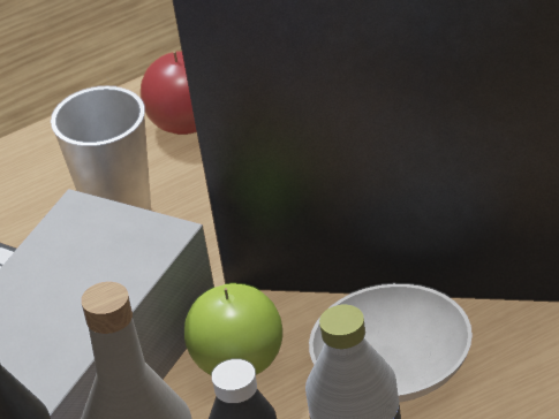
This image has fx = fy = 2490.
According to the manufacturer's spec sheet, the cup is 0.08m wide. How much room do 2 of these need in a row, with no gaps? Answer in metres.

0.16m

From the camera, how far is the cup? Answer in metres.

about 2.36m

